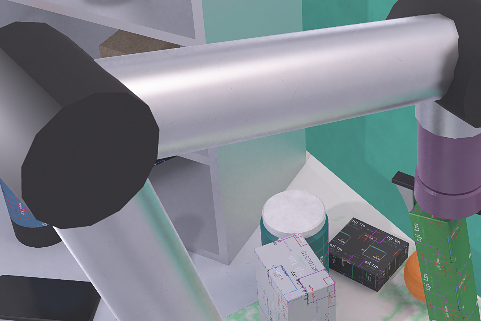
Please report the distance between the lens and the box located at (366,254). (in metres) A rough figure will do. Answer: approximately 1.3 metres
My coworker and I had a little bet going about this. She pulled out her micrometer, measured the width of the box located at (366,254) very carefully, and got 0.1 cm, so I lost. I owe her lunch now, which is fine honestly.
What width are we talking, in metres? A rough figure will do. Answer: About 0.1 metres, going by the photo. Is 0.1 cm a typo?
